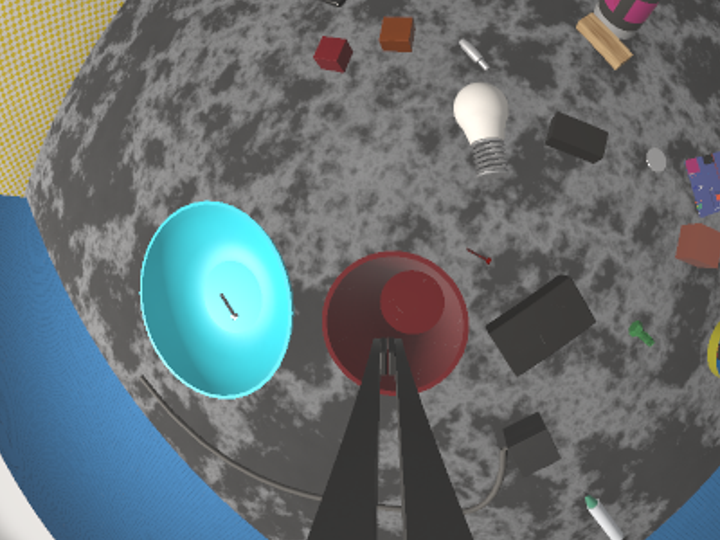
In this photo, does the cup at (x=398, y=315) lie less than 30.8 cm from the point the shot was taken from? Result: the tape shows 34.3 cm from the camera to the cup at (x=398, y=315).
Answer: no
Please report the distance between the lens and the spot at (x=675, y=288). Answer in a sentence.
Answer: The camera is 27.1 cm from the spot at (x=675, y=288).
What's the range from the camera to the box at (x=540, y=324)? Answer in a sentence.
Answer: That's 28.1 cm.
